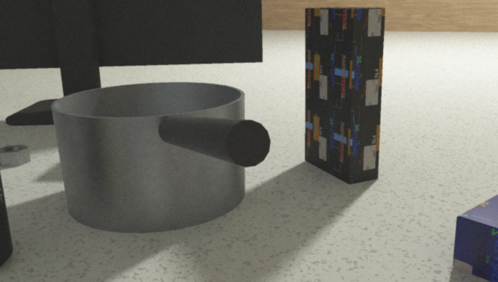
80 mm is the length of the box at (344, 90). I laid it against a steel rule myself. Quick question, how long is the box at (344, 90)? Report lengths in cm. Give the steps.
Actual span ≈ 8.0 cm (your figure)
No estimate is needed, so the answer is 8.0 cm.
